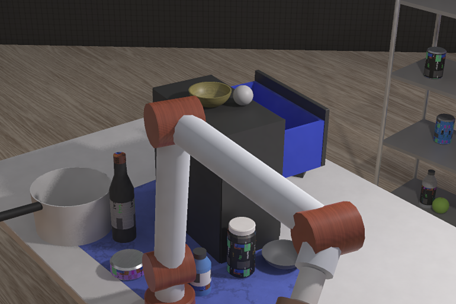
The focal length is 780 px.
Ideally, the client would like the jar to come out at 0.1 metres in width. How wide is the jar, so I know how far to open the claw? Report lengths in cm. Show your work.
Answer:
Distance from the camera ≈ 177.6 cm
Opposite edges: (227, 246), (255, 247)
Span in the image = √((255 − 227)² + (247 − 246)²) = 28 px
Actual span = distance from the camera × span in the image / focal length = 177.6 × 28 / 780 = 6.4 cm
